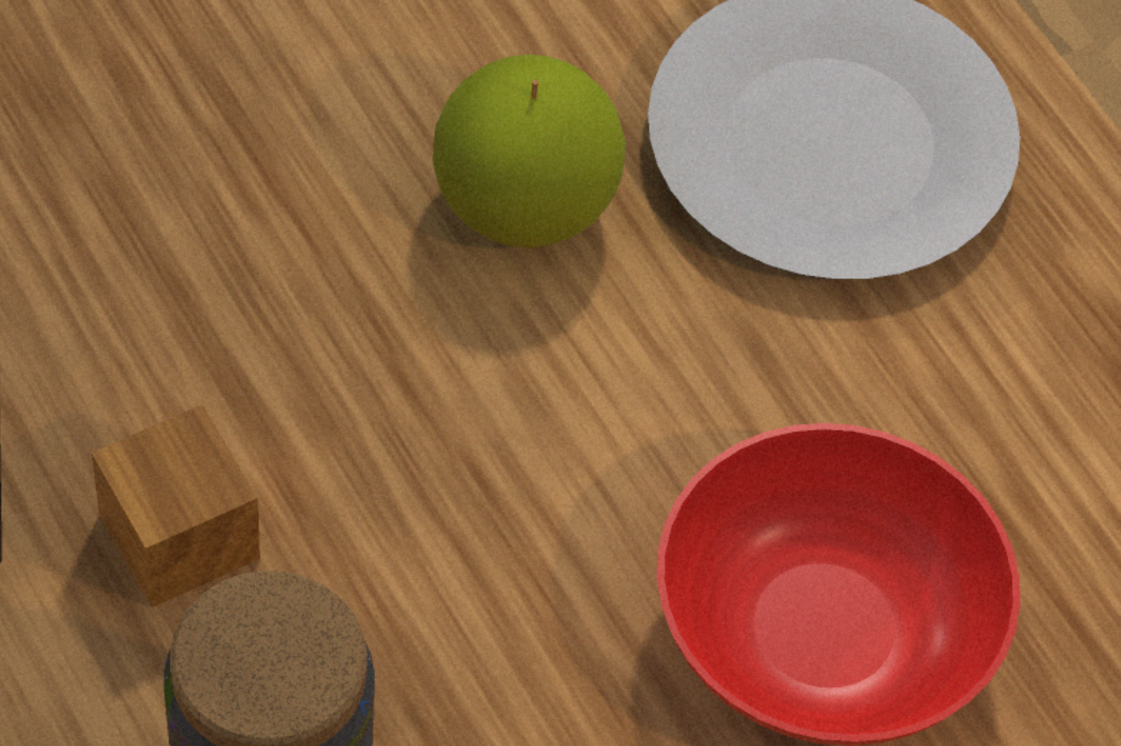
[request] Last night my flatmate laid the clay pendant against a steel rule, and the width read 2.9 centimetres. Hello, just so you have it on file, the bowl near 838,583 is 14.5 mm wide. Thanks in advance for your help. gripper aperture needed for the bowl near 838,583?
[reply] That 14.5 mm doesn't fit this picture. I'd estimate 14.5 centimetres.
